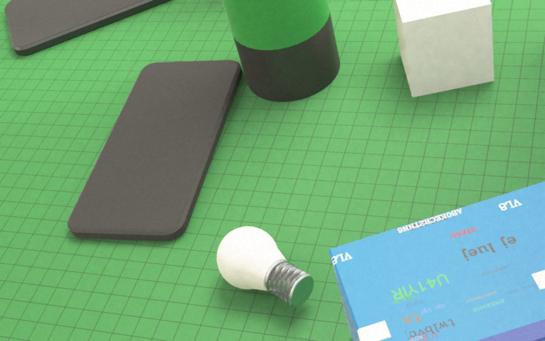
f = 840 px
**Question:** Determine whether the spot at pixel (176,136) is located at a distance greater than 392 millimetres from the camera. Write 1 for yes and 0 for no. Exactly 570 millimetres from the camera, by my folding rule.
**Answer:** 1

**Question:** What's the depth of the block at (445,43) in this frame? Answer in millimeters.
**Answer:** about 531 millimetres

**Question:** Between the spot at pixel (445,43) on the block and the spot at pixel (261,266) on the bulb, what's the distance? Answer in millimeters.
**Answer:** about 193 millimetres

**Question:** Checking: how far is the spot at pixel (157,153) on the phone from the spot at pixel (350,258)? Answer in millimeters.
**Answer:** about 219 millimetres

